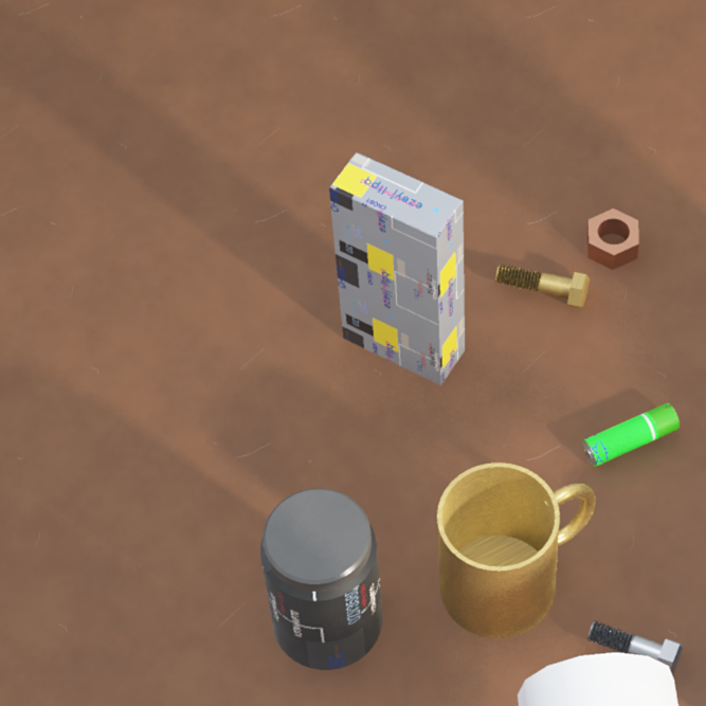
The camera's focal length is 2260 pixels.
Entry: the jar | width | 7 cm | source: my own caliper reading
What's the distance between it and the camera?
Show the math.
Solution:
Real size = 7.0 cm (from the question)
Edge pixels: (267, 588), (378, 569)
Apparent size = sqrt((378 - 267)**2 + (588 - 569)**2) = 113 px
Depth = focal length * real size / apparent size = 2260 * 7.0 / 113 = 140.0 cm
